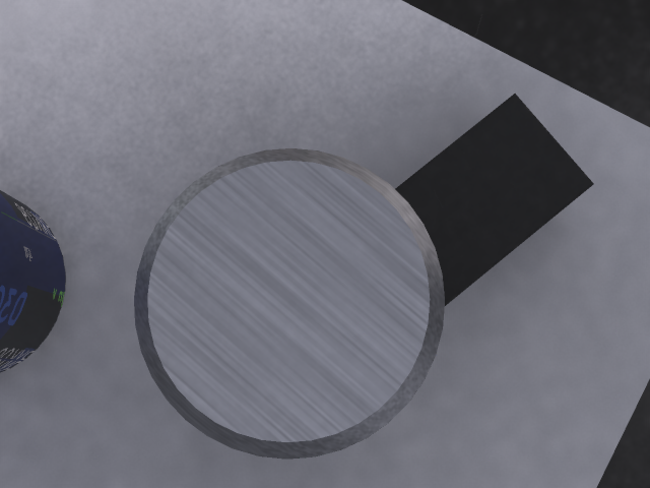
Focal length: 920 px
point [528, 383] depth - 320 mm
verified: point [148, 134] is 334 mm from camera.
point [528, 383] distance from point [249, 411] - 141 mm
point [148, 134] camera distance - 334 mm
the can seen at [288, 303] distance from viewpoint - 214 mm
